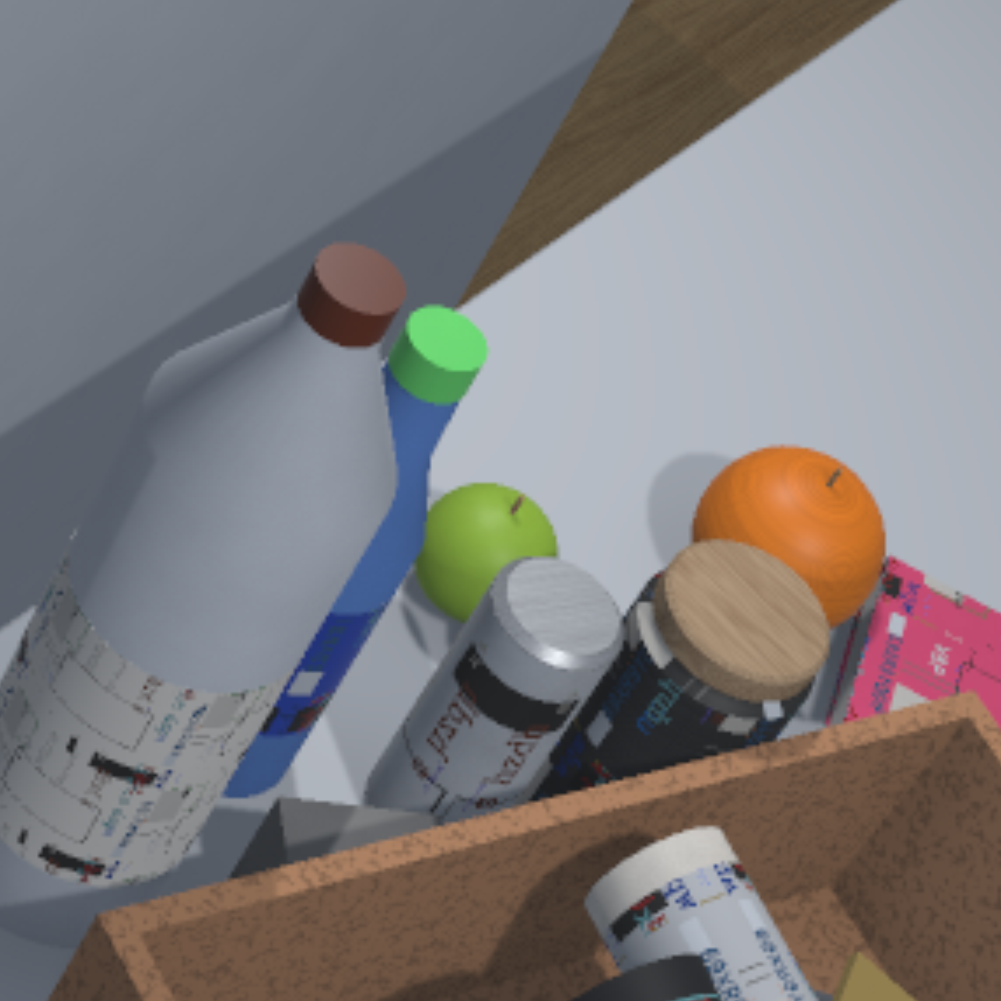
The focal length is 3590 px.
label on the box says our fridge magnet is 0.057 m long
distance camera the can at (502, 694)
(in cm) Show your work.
True span ≈ 11.3 cm
Opposite edges: (430, 812), (585, 570)
Span in pixels = √((585 − 430)² + (812 − 570)²) = 287 px
Depth = focal length × true span ÷ span in pixels = 3590 × 11.3 ÷ 287 = 141.3 cm
